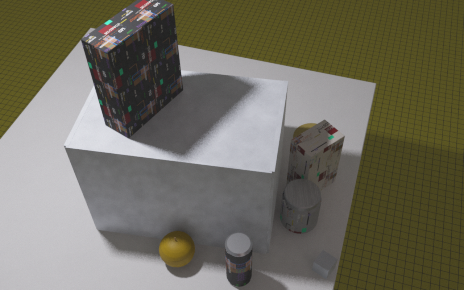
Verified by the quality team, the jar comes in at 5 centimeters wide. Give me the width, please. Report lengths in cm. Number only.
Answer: 5
